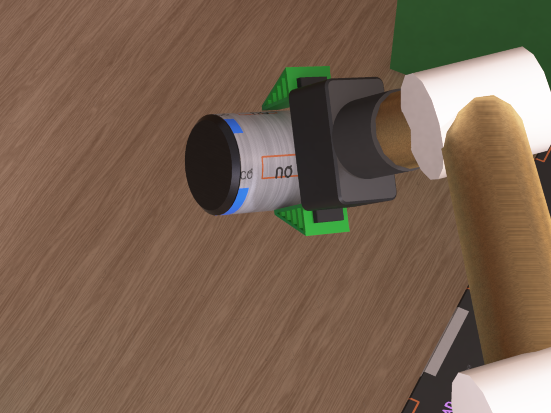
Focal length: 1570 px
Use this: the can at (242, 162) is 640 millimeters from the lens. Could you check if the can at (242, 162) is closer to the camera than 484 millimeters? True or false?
false

